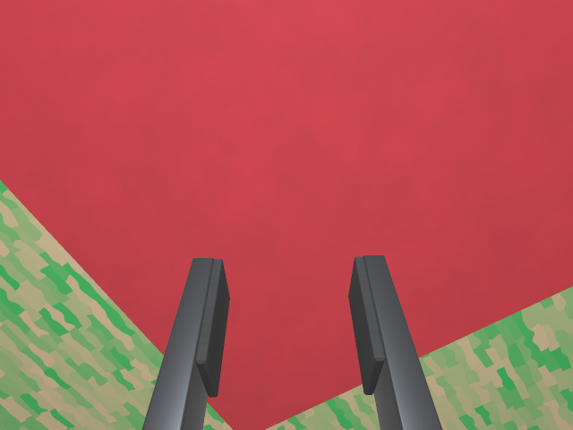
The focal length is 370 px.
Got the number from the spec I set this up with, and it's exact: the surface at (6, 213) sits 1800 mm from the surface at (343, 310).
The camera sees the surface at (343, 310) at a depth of 627 mm.
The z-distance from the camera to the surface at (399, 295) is 615 mm.
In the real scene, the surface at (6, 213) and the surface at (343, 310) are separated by 1800 mm, point to point.
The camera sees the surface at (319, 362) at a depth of 666 mm.
